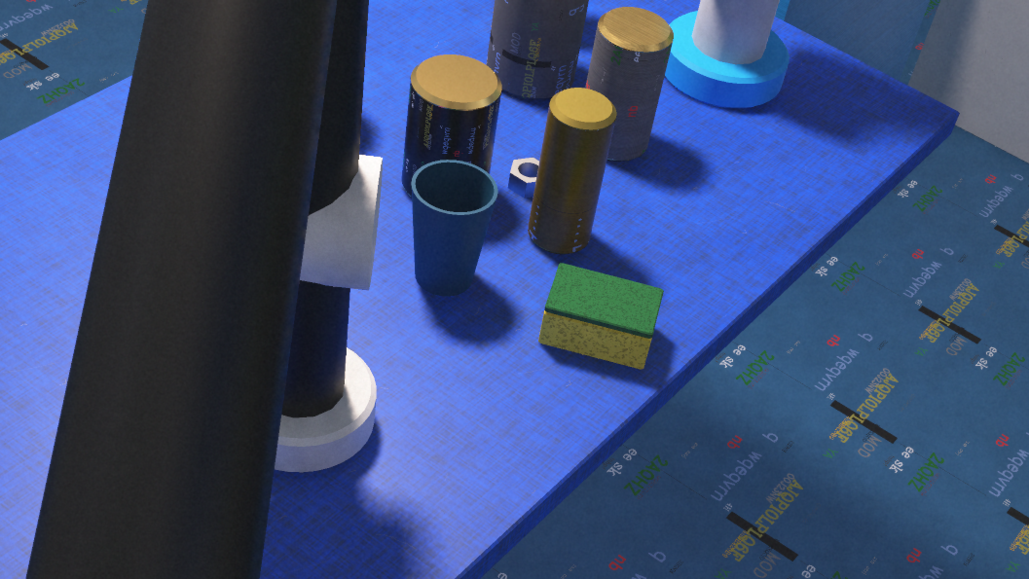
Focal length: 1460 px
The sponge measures 8.5 cm across.
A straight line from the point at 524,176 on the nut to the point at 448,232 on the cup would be 17.3 cm long.
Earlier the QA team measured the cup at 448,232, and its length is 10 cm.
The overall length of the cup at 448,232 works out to 10 cm.
